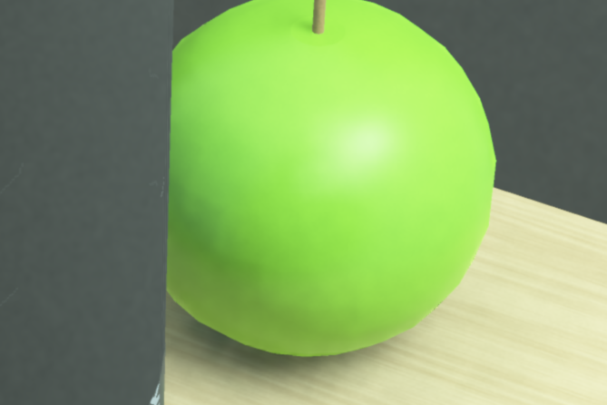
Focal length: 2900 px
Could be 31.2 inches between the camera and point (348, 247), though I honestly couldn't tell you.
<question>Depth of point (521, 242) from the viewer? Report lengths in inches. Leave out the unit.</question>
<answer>26</answer>
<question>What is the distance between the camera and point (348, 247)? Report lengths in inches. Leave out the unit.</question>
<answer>22.9</answer>
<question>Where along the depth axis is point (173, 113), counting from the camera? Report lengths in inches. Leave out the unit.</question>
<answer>23.3</answer>
